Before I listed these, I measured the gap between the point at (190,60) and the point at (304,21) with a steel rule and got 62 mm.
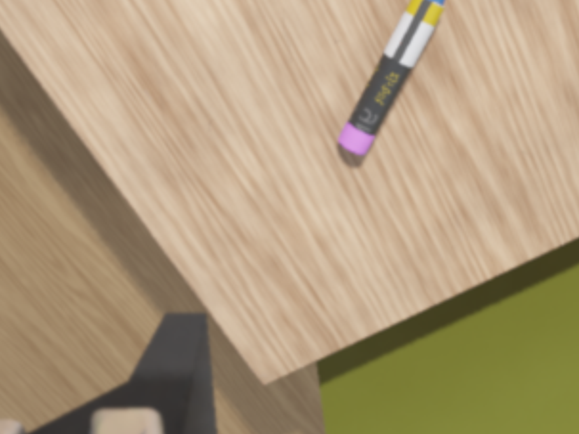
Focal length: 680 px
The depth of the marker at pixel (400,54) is 340 mm.
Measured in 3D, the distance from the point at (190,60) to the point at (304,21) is 62 mm.
